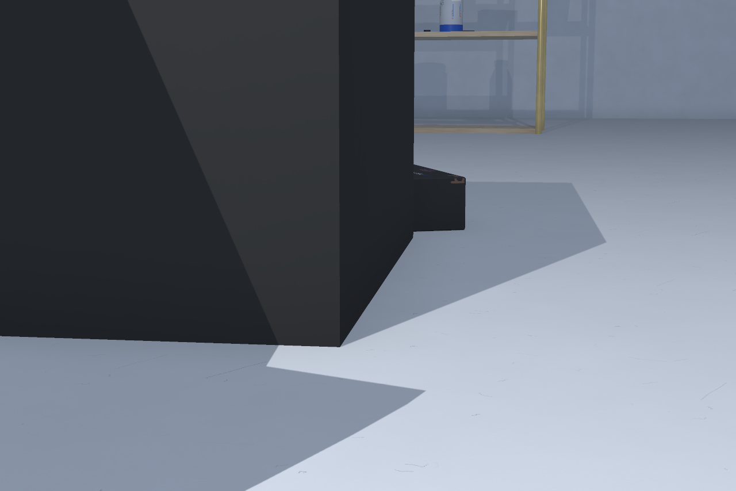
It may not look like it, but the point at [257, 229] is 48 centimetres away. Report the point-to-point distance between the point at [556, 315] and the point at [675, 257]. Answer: 22 centimetres
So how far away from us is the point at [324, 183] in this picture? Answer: 47 centimetres
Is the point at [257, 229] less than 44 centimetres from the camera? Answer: no
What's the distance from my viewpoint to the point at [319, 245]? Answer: 48 centimetres
